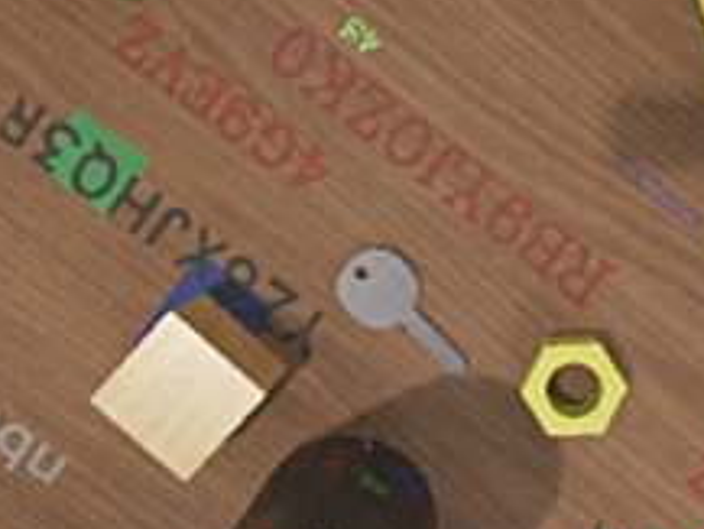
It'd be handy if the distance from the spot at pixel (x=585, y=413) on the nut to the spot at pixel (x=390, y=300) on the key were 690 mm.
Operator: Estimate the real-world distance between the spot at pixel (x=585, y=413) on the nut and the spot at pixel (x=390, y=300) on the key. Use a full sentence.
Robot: A string stretched from the spot at pixel (x=585, y=413) on the nut to the spot at pixel (x=390, y=300) on the key would measure 64 mm.
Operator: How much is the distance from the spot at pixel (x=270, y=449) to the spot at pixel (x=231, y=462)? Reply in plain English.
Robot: Straight-line distance, the spot at pixel (x=270, y=449) to the spot at pixel (x=231, y=462): 12 mm.
